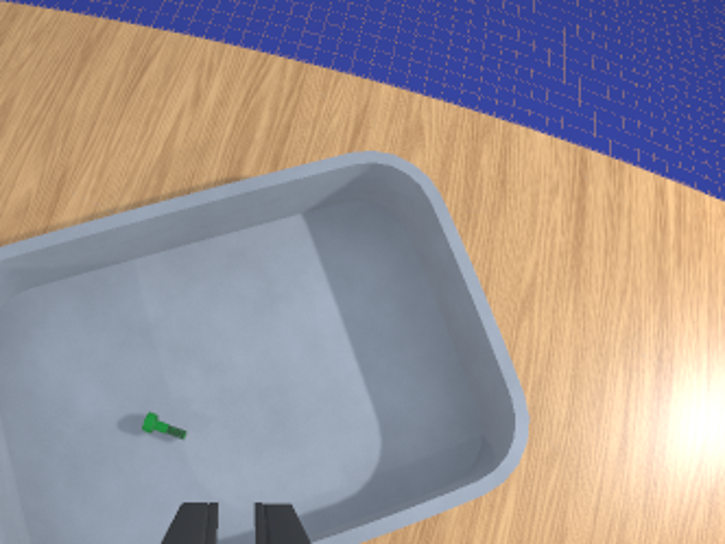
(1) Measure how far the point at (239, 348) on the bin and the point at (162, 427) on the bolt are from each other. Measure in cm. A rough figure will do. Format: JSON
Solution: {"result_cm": 6}
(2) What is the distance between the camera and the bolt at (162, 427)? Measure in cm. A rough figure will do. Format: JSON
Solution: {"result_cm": 34}
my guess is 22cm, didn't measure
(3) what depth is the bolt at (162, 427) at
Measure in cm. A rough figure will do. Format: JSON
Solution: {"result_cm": 34}
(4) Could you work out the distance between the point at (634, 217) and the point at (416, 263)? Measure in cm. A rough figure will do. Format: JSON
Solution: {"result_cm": 18}
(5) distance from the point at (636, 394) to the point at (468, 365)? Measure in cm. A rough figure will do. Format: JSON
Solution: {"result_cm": 13}
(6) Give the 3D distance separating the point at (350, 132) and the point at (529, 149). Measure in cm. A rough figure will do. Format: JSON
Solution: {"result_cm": 13}
